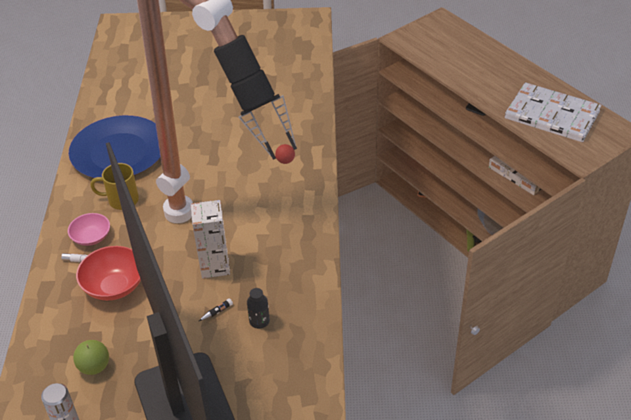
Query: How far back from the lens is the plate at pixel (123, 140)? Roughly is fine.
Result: 2.6 m.
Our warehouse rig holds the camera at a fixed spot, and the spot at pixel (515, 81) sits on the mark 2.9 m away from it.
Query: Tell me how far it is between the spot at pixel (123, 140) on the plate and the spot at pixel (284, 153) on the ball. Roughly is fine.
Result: 0.8 m.
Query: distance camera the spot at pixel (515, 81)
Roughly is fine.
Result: 2.9 m.
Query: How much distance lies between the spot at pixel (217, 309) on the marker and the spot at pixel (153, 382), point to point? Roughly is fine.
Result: 0.2 m.
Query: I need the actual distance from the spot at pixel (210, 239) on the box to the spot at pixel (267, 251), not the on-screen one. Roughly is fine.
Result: 0.2 m.
